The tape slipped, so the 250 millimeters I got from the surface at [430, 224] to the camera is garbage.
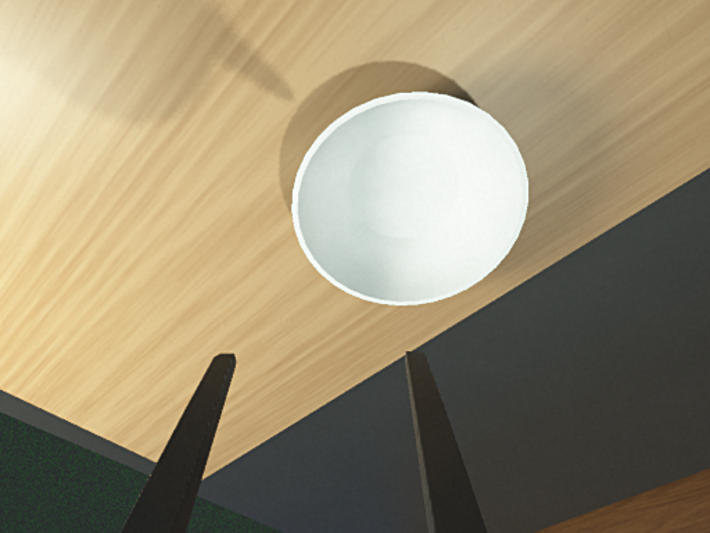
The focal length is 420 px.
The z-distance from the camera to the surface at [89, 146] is 253 millimeters.
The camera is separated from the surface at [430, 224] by 275 millimeters.
